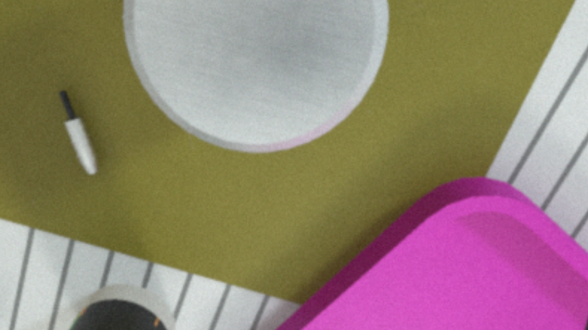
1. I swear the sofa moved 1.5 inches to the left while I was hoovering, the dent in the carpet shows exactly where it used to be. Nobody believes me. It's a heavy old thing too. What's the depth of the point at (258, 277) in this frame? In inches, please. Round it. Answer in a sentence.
That's 13 inches.
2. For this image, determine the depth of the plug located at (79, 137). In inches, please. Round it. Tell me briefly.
11 inches, roughly.
